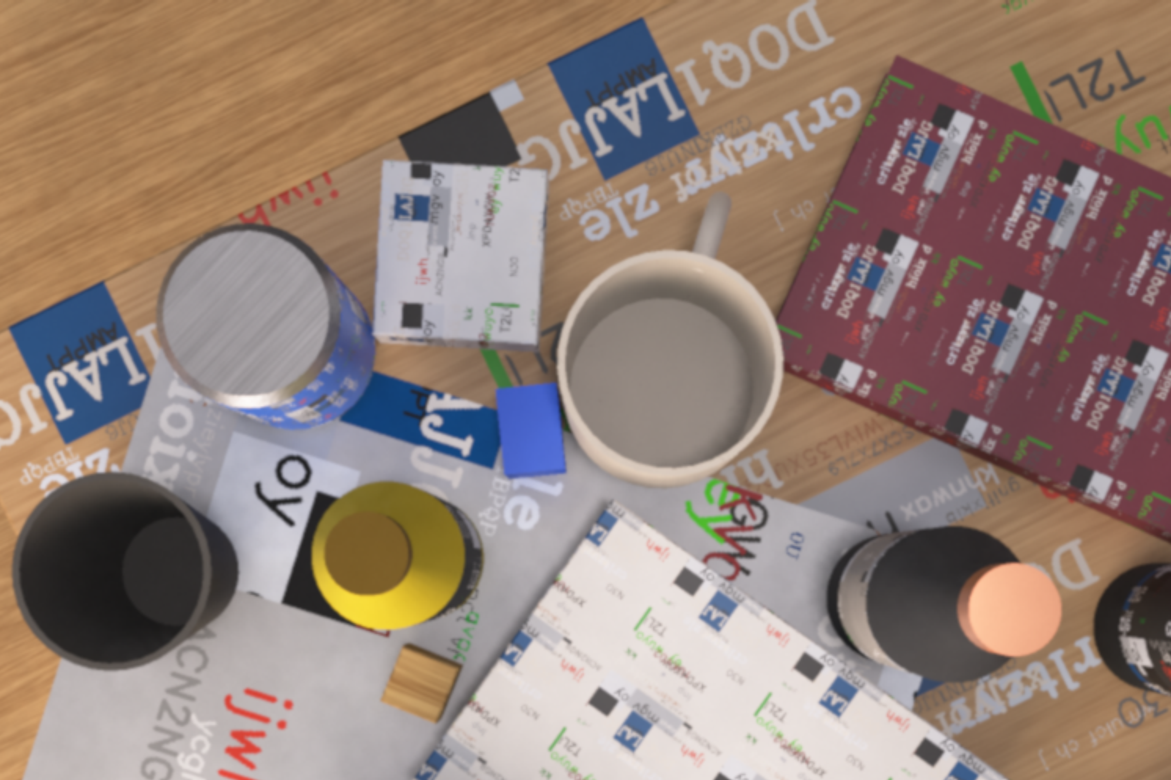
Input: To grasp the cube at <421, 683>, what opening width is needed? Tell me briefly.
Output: Edge to edge, the cube at <421, 683> spans 2.8 cm.
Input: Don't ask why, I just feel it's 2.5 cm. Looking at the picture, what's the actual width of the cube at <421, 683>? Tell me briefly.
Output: The true width of the cube at <421, 683> is 2.8 cm.
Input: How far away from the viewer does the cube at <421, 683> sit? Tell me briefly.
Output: Measured from the camera, the cube at <421, 683> is 73.8 cm away.
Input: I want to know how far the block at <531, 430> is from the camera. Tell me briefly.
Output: The depth of the block at <531, 430> is 73 cm.
